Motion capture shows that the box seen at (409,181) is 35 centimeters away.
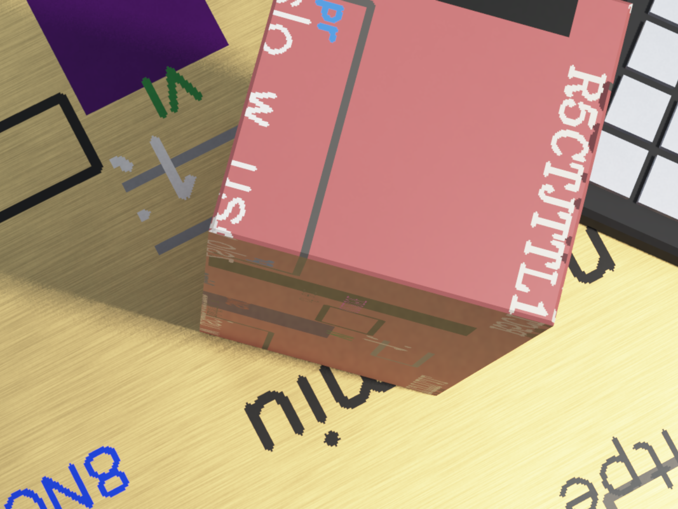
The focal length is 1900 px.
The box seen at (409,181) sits 35 centimeters from the camera.
